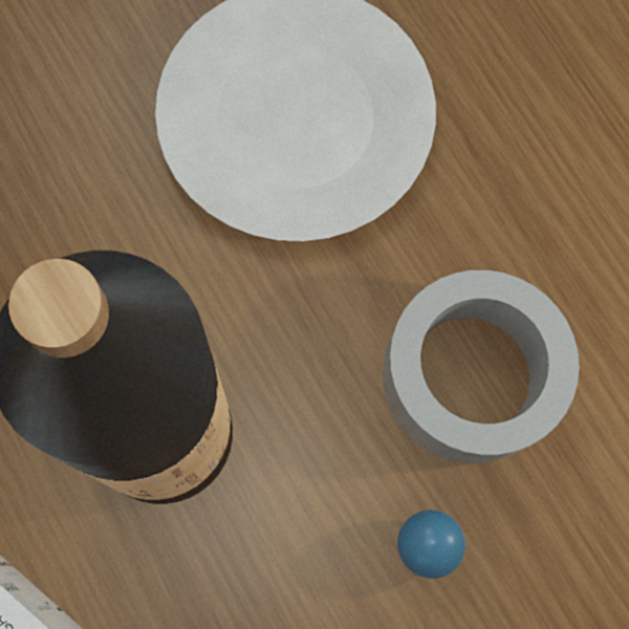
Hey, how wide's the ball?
0.039 m
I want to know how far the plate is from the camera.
0.681 m
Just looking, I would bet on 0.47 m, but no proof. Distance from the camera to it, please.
0.681 m
